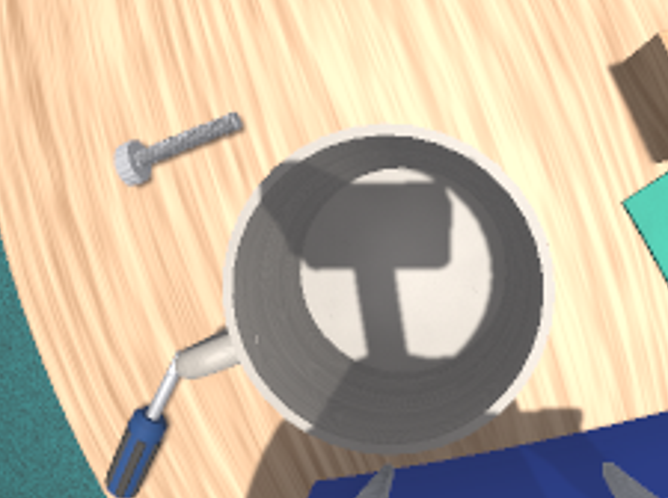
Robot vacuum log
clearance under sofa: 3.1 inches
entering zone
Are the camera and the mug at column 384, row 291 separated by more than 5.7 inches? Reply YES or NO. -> YES
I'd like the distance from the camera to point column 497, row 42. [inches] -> 7.6 inches
